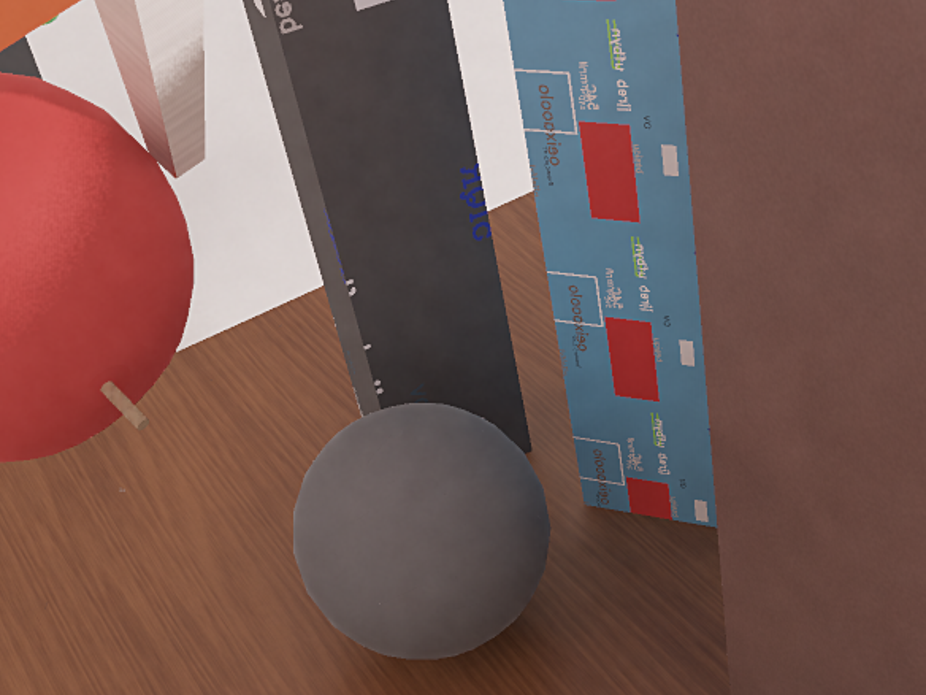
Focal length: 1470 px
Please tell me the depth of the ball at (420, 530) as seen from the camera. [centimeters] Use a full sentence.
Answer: The depth of the ball at (420, 530) is 34.9 cm.
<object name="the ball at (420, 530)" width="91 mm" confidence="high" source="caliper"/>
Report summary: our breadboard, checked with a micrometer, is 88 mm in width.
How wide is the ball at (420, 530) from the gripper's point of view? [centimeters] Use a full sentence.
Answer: The width of the ball at (420, 530) is 9.1 cm.
